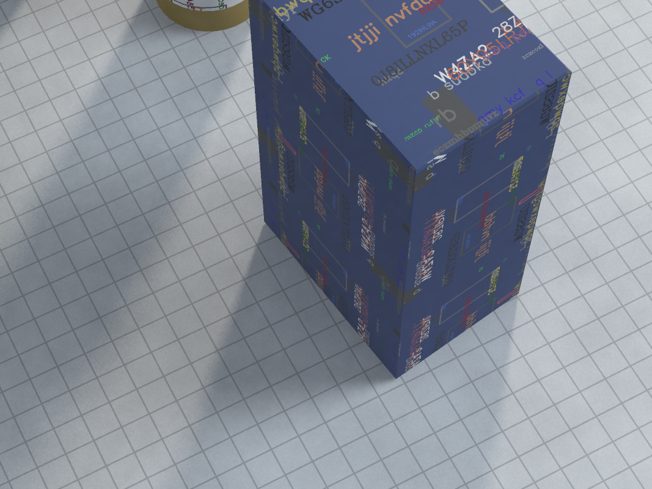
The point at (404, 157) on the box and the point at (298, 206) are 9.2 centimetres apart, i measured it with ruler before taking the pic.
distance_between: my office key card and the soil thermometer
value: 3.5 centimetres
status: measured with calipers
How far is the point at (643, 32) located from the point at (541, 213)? It comes to 7.9 centimetres.
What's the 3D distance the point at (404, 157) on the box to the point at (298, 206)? 9.2 centimetres, as you mentioned.
